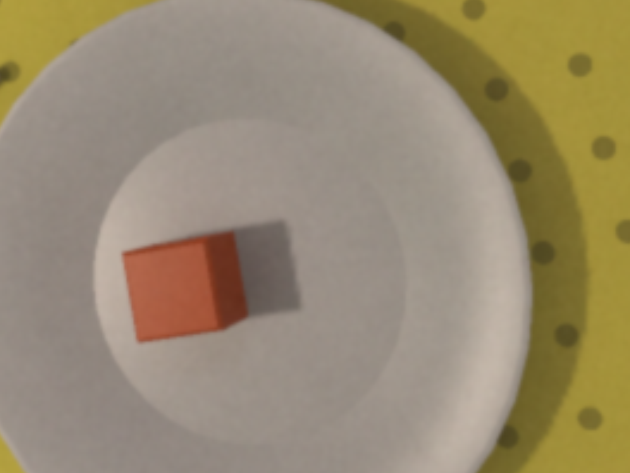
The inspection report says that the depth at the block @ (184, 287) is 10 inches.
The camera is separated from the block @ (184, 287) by 10 inches.
